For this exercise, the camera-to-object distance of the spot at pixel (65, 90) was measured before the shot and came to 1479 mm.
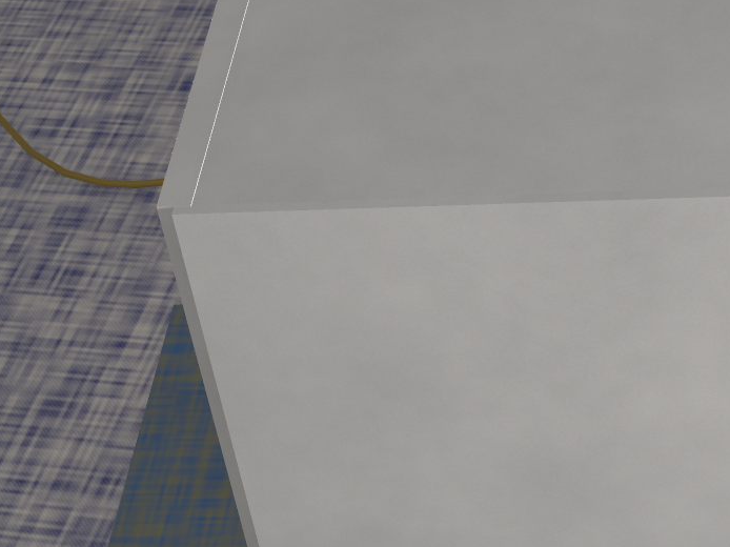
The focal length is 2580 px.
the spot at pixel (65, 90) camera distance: 1479 mm
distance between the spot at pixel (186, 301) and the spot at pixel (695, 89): 158 mm
